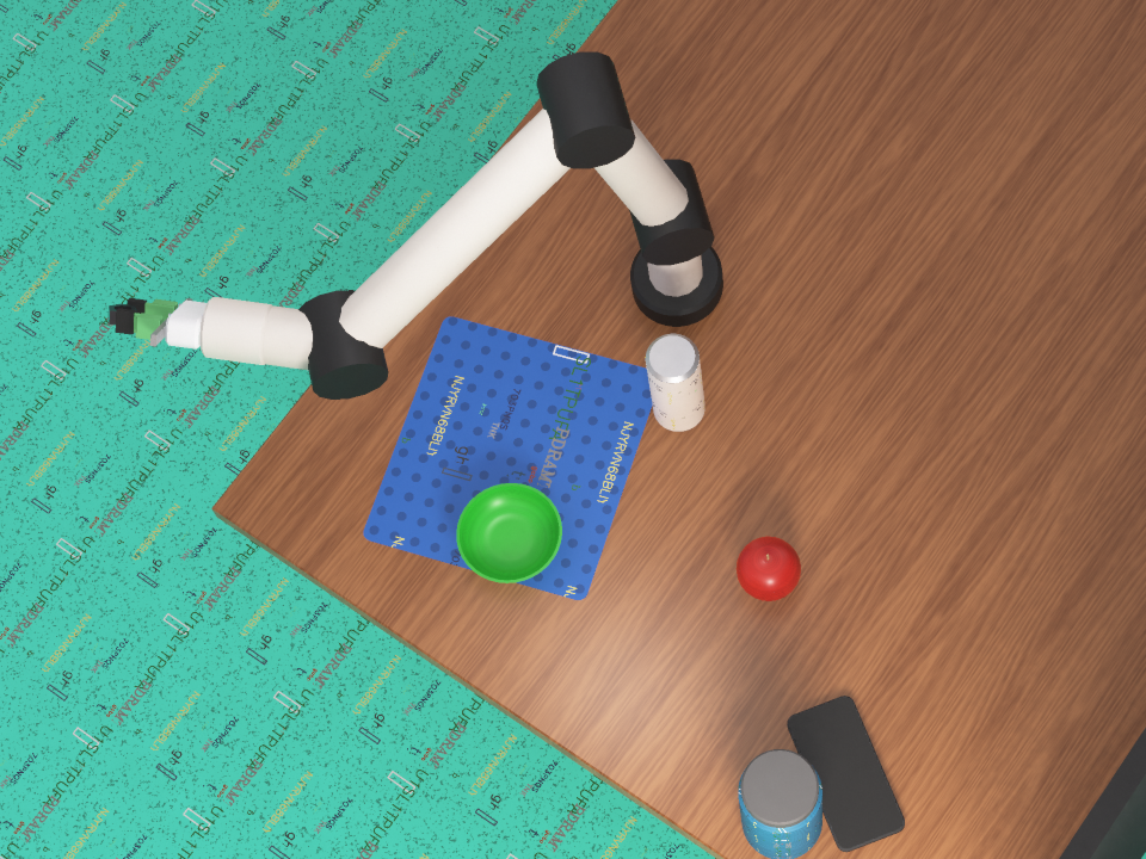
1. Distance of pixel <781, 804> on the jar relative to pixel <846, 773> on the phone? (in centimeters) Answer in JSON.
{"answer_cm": 15}
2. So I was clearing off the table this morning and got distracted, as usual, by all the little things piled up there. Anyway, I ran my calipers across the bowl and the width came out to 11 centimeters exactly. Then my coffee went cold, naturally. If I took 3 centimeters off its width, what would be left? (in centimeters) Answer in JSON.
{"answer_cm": 8}
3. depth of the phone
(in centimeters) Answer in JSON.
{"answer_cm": 260}
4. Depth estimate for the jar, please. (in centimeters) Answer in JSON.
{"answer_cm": 246}
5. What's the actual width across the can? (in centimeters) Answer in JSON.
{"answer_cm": 5}
